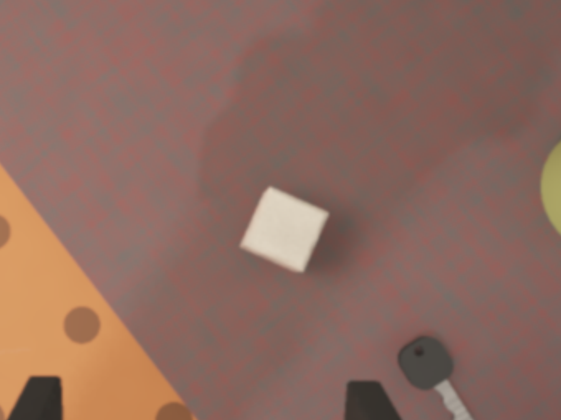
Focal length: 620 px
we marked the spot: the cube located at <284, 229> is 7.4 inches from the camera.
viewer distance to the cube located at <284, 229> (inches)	7.4
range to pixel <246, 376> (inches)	7.9
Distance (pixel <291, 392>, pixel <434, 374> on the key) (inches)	1.8
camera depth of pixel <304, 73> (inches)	8.4
